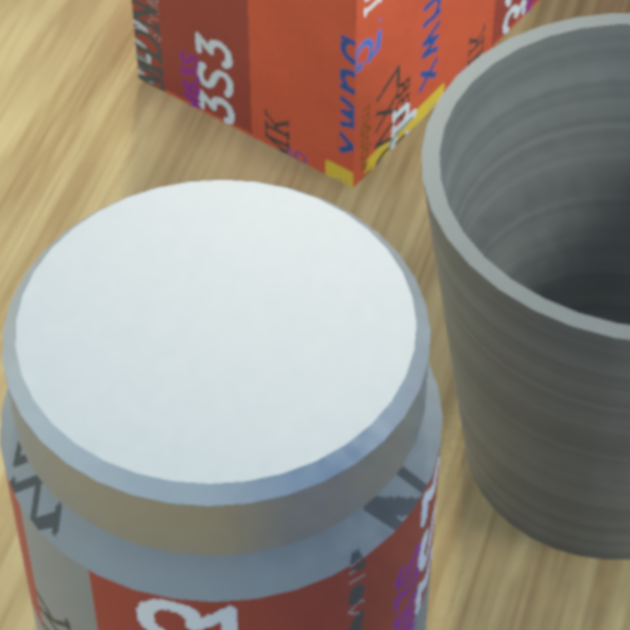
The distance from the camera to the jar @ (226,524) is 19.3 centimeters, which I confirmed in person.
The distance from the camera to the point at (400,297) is 20.6 centimeters.
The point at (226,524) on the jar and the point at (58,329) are 2.7 centimeters apart.
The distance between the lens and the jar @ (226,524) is 19.3 centimeters.
